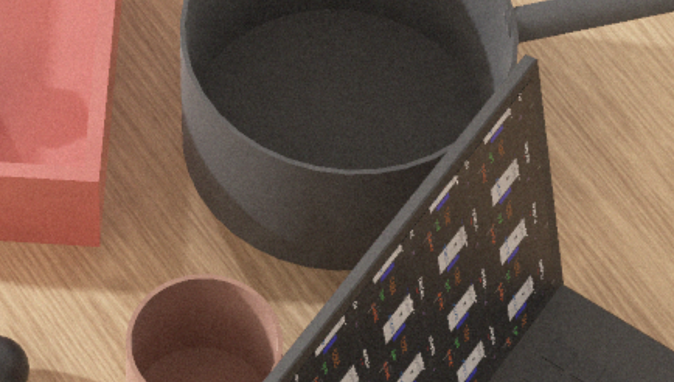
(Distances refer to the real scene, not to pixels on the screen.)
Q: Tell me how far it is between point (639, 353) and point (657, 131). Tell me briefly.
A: 0.17 m
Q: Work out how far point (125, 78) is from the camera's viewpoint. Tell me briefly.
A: Its depth is about 1.81 m.
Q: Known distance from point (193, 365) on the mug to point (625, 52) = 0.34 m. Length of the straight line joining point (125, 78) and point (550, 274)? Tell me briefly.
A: Straight line: 0.29 m.
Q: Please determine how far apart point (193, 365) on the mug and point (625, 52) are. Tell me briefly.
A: 0.34 m
